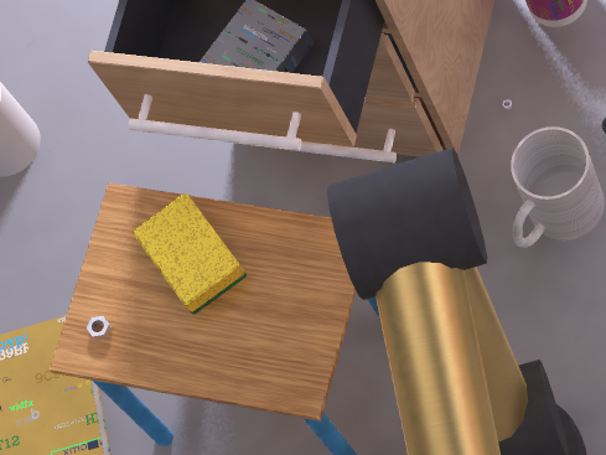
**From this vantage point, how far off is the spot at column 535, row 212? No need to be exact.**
approximately 2.4 meters

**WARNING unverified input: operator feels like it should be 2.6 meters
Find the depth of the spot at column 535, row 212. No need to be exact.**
approximately 2.4 meters

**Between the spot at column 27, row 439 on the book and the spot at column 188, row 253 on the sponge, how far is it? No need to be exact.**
approximately 0.4 meters

